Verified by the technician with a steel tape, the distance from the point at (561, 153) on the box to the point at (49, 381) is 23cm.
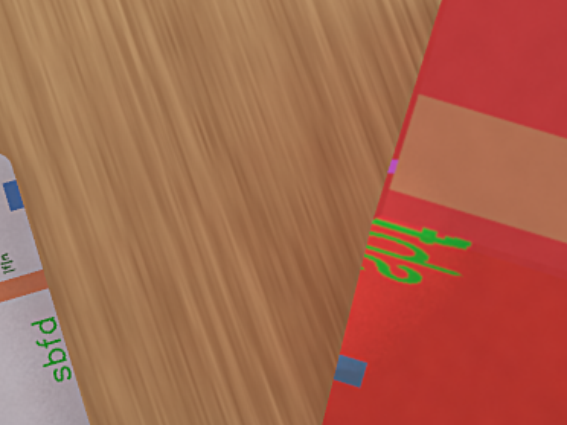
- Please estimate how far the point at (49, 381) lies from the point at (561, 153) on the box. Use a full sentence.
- Between the point at (561, 153) on the box and the point at (49, 381), the distance is 23cm.
